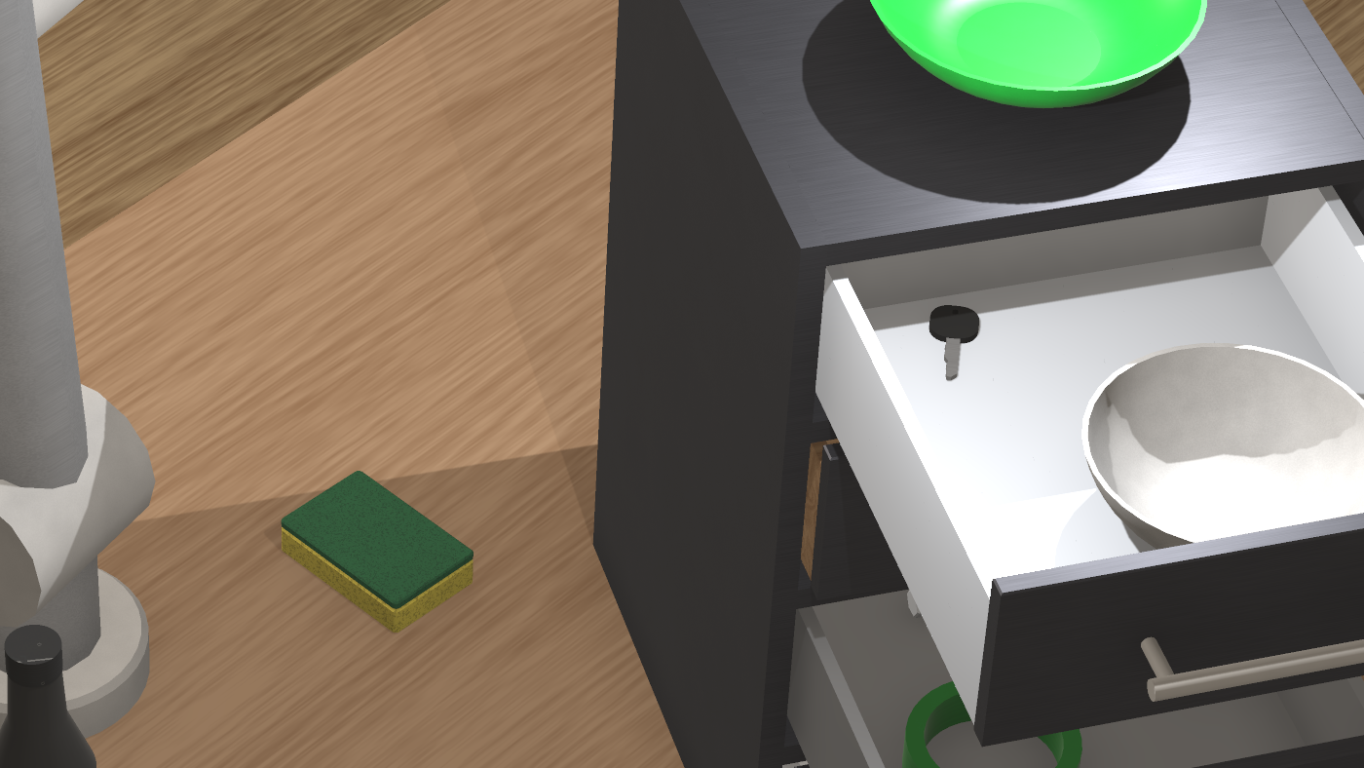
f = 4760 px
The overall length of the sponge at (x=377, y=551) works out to 11 cm.
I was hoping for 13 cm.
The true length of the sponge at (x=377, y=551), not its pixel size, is 11 cm.
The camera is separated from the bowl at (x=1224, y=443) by 244 cm.
